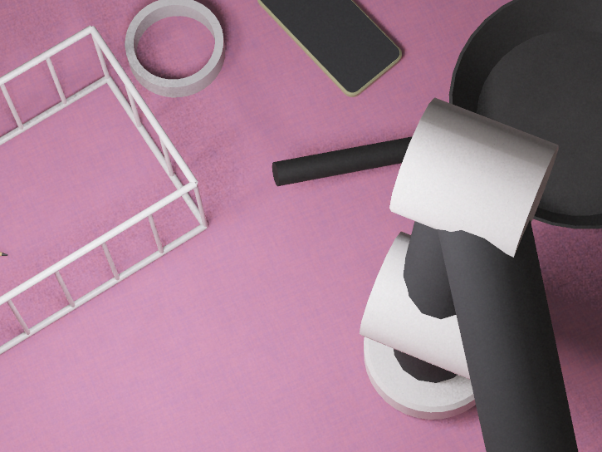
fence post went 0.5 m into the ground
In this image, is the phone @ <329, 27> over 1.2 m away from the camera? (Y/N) Y.
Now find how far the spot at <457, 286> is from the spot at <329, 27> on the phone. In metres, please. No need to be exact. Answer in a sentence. Taking depth into account, the spot at <329, 27> on the phone and the spot at <457, 286> are 0.4 m apart.
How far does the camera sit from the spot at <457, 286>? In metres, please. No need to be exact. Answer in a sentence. The spot at <457, 286> sits 1.4 m from the camera.
